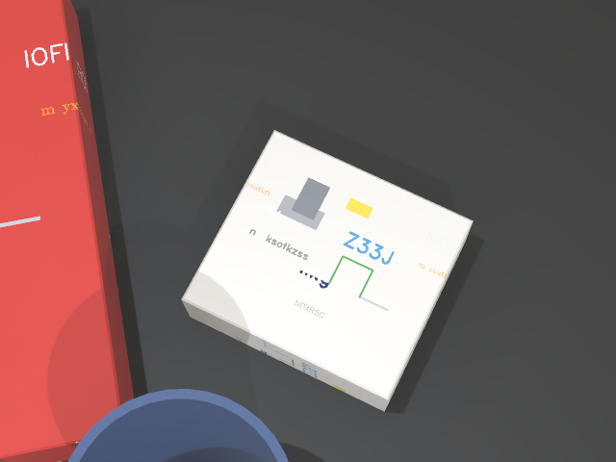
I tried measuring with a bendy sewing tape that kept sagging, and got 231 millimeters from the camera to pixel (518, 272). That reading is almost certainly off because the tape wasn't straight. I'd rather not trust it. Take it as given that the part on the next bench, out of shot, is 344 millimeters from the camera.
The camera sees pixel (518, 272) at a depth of 443 millimeters.
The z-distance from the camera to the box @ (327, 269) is 415 millimeters.
